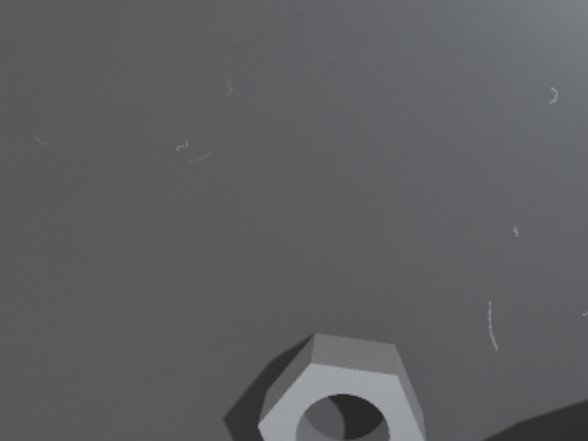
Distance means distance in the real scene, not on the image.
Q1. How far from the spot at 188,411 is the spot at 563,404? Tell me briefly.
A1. Roughly 7.1 centimeters in a straight line.

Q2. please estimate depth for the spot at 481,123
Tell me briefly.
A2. I'd estimate 14.1 centimeters.

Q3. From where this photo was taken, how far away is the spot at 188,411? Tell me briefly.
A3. Roughly 15.9 centimeters from the viewpoint.

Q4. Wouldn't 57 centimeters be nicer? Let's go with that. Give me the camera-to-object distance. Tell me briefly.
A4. Roughly 15.9 centimeters.

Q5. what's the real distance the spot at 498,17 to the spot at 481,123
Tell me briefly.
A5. My estimate is 1.8 centimeters.

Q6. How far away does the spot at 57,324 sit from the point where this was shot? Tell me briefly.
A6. 15.7 centimeters from the camera.

